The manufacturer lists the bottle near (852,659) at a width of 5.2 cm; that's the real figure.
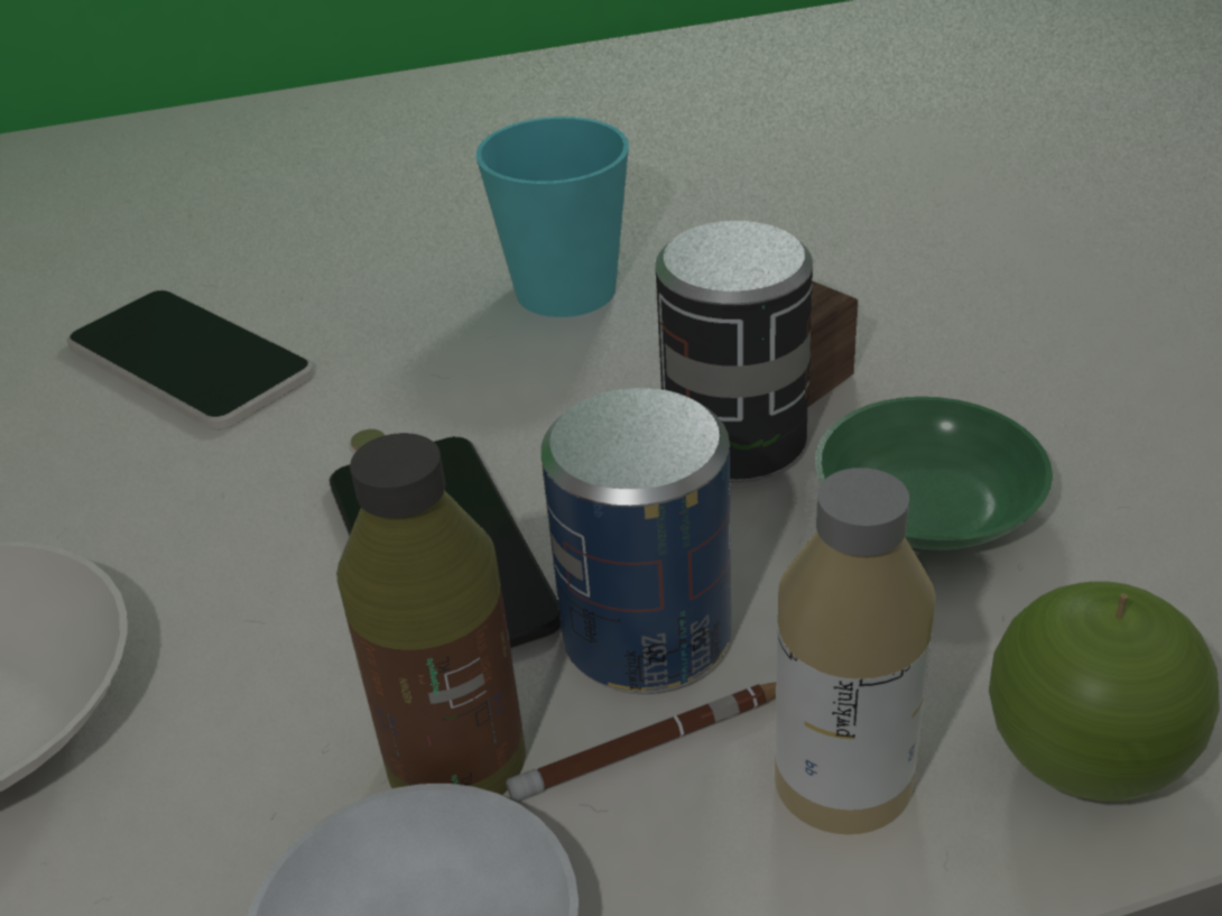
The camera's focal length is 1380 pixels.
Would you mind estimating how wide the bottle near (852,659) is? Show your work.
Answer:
True span = 5.2 cm (your figure)
Answer: 5.2 cm
